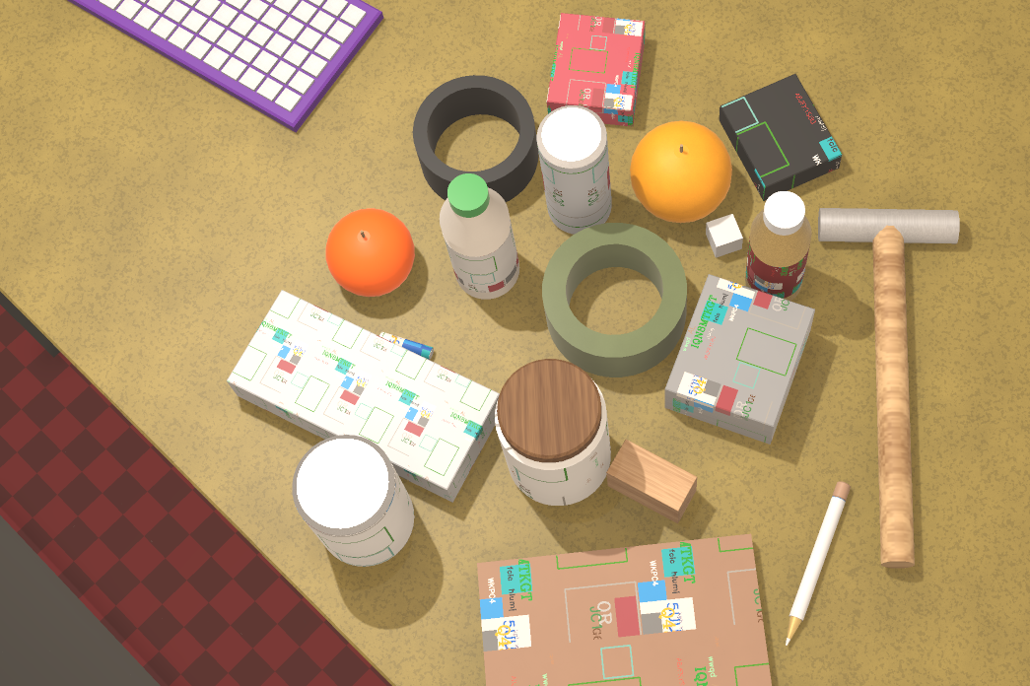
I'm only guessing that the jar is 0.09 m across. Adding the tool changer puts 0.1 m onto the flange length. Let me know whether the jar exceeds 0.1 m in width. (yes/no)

no

